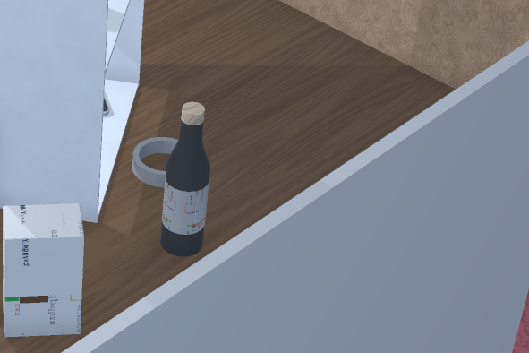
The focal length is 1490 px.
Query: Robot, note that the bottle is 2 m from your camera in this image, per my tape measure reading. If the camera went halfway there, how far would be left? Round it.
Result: 1 m
